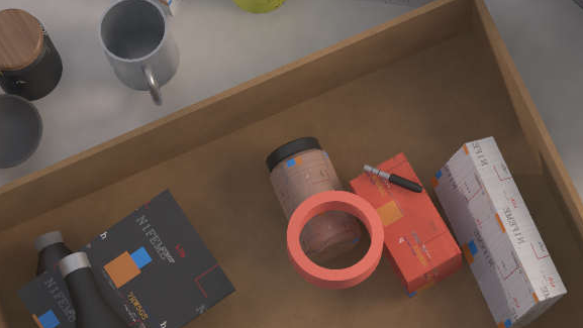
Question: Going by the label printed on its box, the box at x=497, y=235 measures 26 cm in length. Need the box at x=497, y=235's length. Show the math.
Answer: Actual span ~ 26.0 cm (given)
Answer: 26.0 cm
